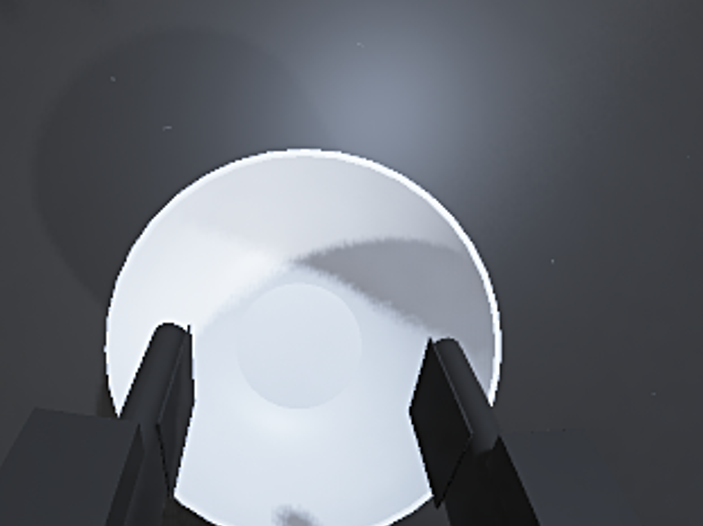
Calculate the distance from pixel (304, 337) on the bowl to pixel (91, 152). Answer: 0.167 meters
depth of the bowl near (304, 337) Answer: 0.246 meters
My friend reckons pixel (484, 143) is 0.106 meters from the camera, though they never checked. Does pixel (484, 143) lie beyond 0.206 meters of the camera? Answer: yep
